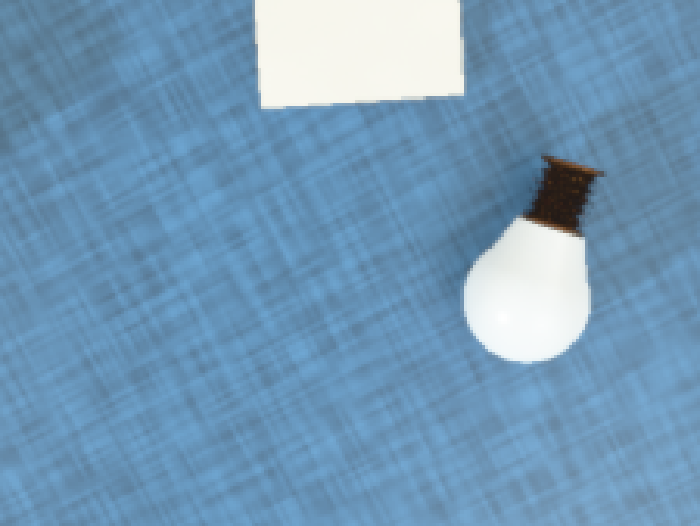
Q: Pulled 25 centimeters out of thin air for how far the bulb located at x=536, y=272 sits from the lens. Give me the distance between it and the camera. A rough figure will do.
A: Depth: 28 centimeters.
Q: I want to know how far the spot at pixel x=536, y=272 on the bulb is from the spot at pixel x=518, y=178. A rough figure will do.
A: They're about 3 centimeters apart.
